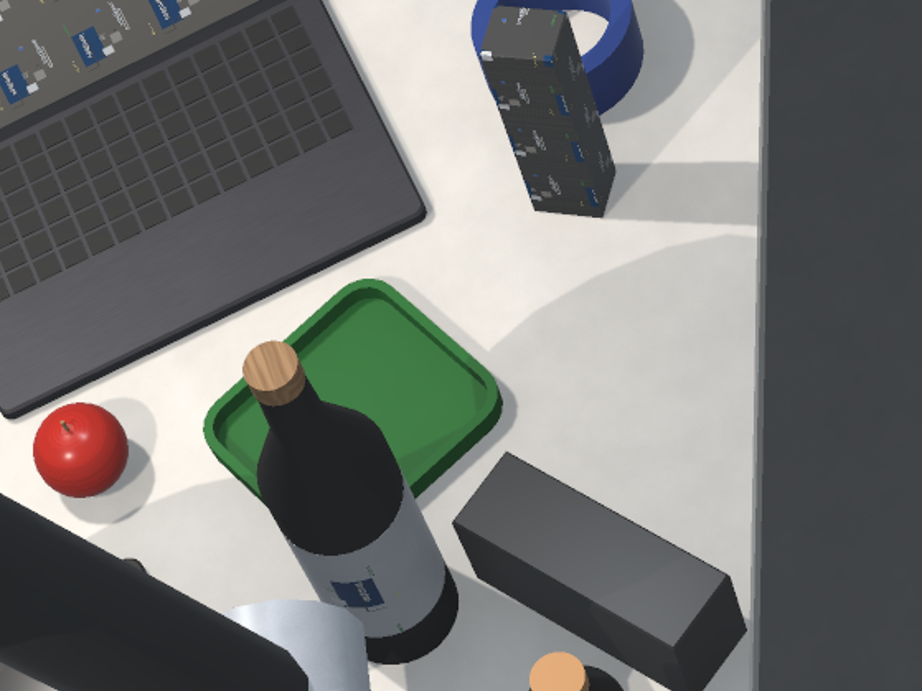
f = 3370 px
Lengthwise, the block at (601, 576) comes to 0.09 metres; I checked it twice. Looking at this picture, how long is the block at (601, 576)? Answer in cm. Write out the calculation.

Actual span = 9.0 cm (your figure)
So the length is 9.0 cm.
